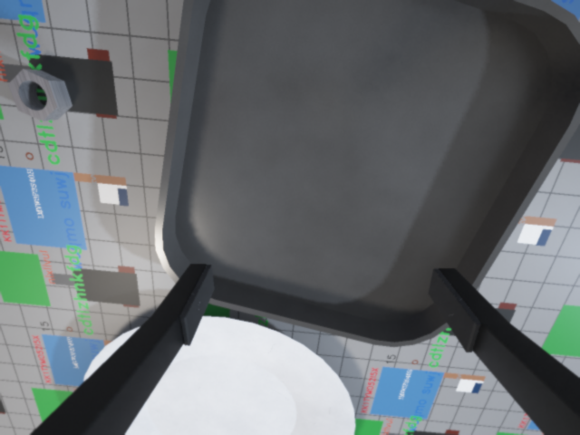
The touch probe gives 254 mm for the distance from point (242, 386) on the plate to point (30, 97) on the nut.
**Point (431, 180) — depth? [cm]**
19.1

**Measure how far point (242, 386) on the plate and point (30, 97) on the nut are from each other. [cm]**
25.4

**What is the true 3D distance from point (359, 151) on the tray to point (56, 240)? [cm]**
21.8

